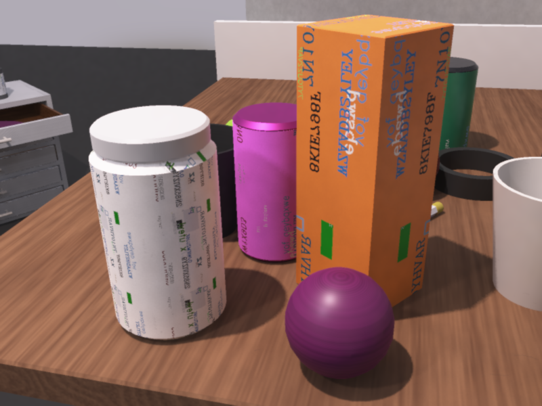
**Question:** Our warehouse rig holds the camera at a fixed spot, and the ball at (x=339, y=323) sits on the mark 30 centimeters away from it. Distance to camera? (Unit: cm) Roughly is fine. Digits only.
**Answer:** 30

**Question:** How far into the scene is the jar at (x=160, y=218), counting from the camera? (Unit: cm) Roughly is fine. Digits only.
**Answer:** 32

